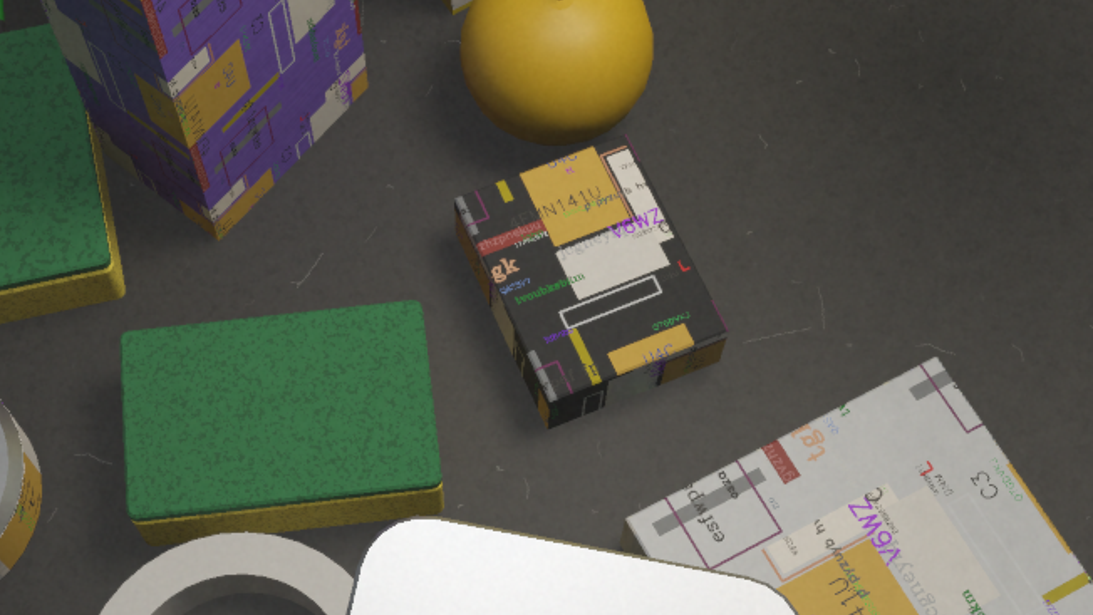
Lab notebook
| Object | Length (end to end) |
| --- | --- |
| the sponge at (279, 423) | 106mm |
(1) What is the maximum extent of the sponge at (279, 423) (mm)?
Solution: 106mm end to end.
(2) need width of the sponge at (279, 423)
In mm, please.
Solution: 75mm
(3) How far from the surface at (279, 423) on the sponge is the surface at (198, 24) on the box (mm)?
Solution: 137mm
